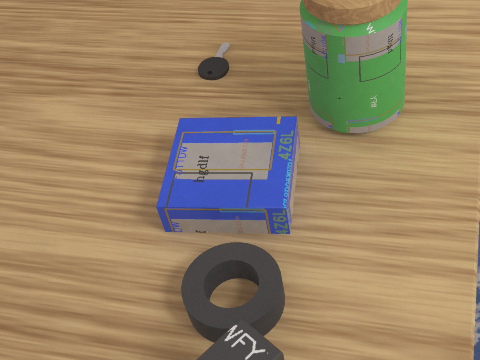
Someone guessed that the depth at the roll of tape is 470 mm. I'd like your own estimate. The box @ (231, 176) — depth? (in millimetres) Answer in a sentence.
The box @ (231, 176) is at a depth of 450 mm.
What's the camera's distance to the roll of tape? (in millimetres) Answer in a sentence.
The range from the camera to the roll of tape is 423 mm.
